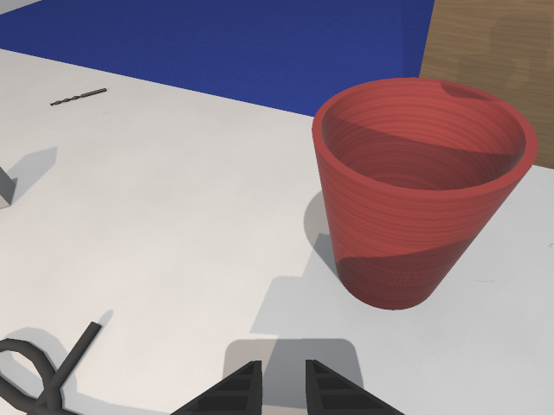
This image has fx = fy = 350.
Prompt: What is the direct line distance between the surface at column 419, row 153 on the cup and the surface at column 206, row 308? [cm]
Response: Estimated: 11.6 cm.

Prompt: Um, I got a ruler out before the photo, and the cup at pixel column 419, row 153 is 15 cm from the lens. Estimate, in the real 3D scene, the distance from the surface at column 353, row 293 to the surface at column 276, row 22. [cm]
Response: I get 295.4 cm.

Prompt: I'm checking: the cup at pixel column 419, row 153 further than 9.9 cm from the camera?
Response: Yes

